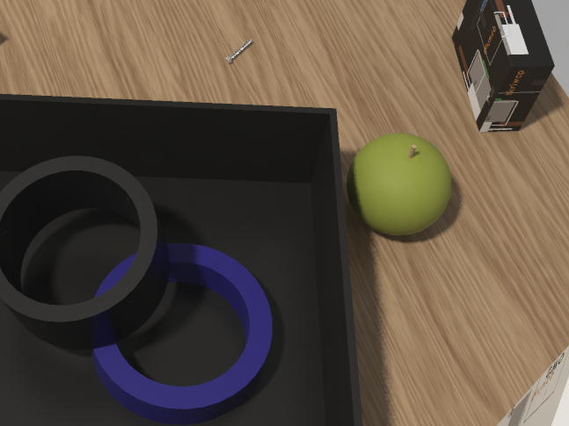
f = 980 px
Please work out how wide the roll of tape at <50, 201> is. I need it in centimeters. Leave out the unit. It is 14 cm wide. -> 14
